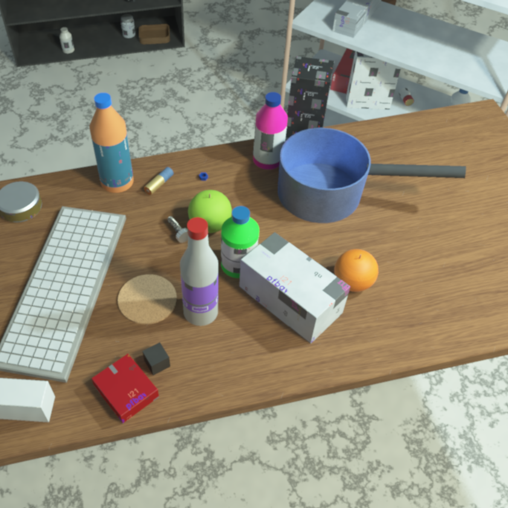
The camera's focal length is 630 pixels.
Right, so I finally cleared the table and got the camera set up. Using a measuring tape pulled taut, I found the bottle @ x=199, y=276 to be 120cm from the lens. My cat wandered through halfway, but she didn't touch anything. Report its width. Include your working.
Depth = 120.0 cm (as stated)
Endpoints: (180, 271), (217, 271)
Apparent span = 217 - 180 = 37 px
Real span = depth * apparent span / focal length = 120.0 * 37 / 630 = 7.0 cm
